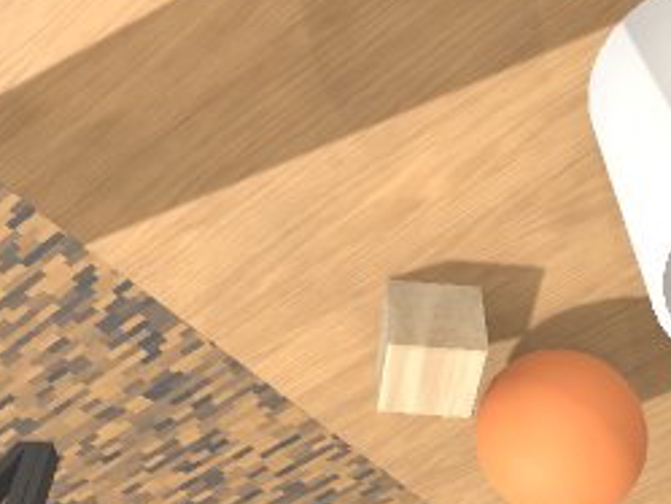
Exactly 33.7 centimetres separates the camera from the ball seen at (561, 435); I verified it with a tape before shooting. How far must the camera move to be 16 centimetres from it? 17.7 centimetres
